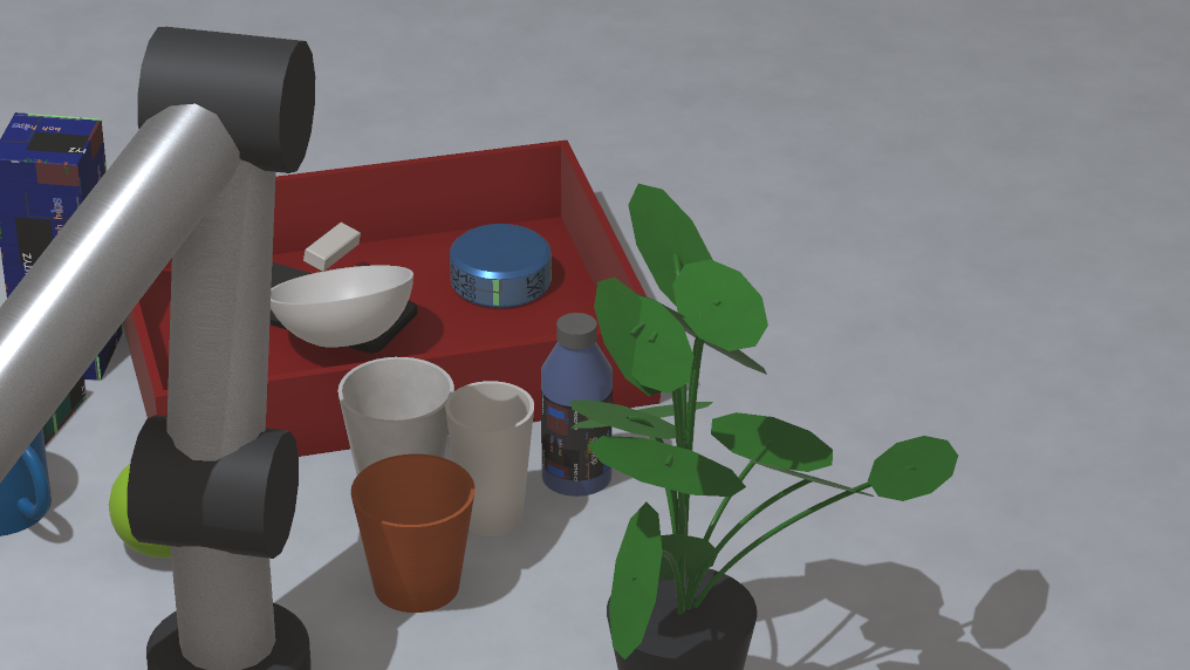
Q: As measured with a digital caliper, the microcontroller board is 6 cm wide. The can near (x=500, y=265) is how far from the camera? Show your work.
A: Physical size ≈ 8.4 cm
Endpoints: (450, 265), (551, 265)
Size in pixels = 551 − 450 = 101 px
Focal length ≈ 3150 px
Distance from the camera = focal length × physical size ÷ size in pixels = 3150 × 8.4 ÷ 101 = 262.0 cm
